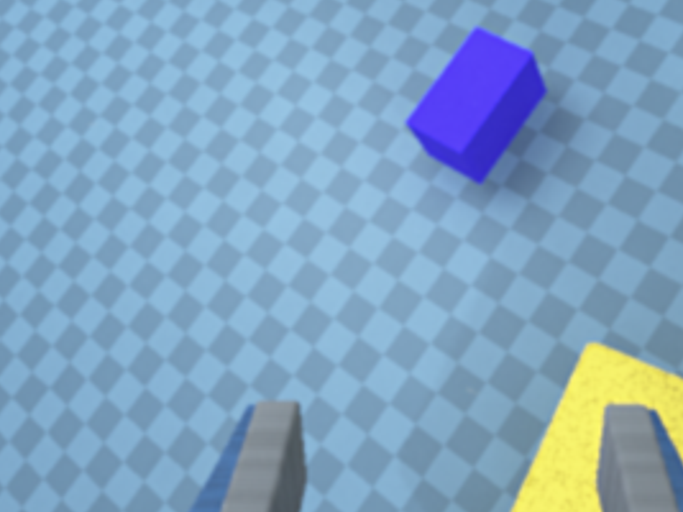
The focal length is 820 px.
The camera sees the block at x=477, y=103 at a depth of 0.3 m.
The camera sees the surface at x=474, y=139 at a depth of 0.3 m.
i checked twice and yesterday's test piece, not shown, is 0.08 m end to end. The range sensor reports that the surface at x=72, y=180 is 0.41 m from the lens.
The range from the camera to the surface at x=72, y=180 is 0.41 m.
